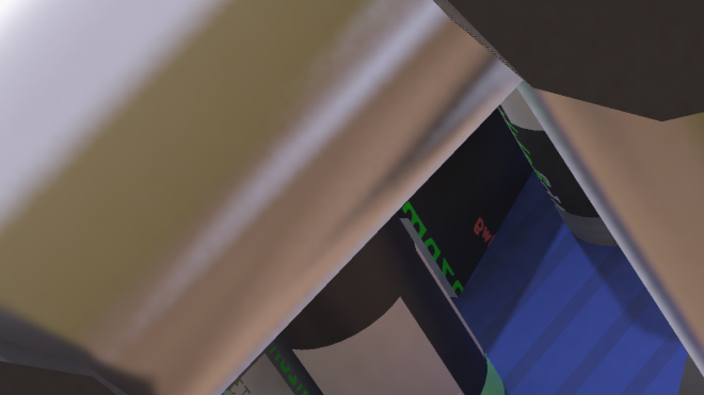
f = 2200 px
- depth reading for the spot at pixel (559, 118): 37.3 centimeters
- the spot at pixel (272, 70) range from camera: 33.2 centimeters
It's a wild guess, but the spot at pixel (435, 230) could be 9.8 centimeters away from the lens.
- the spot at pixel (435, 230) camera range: 81.6 centimeters
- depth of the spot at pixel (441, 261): 81.9 centimeters
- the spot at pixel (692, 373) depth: 48.9 centimeters
